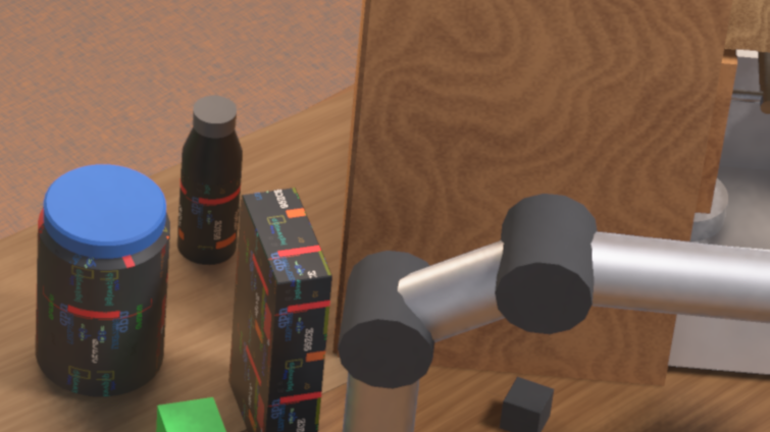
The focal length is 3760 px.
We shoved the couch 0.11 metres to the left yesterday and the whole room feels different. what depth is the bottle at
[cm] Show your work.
Real span ~ 4.2 cm
Opposite edges: (181, 178), (241, 182)
Span in the image = sqrt((241 - 181)**2 + (182 - 178)**2) = 60 px
Depth = focal length * real span / span in the image = 3760 * 4.2 / 60 = 263.2 cm
